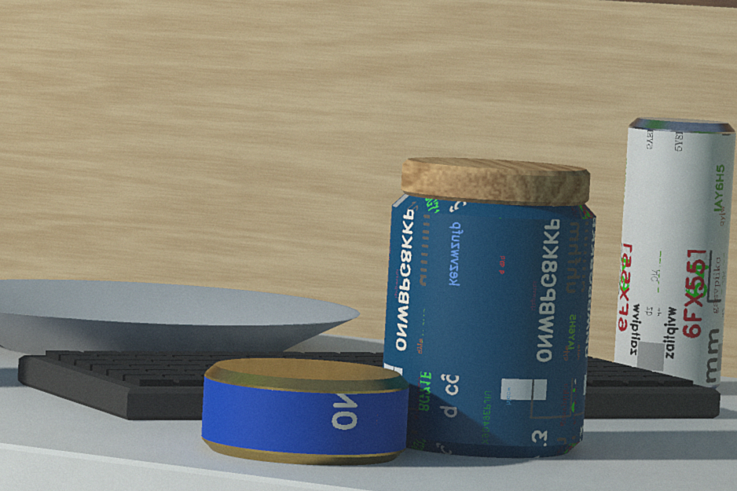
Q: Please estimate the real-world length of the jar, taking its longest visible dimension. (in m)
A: 0.13 meters
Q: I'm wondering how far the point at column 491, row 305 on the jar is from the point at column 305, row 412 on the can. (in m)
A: 0.1 meters
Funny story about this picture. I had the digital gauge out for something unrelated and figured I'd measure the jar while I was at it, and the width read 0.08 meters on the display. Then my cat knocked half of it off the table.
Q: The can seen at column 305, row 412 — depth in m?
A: 1.49 meters
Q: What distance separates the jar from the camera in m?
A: 1.53 meters
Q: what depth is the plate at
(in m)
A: 1.96 meters
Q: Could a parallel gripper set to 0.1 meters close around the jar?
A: yes
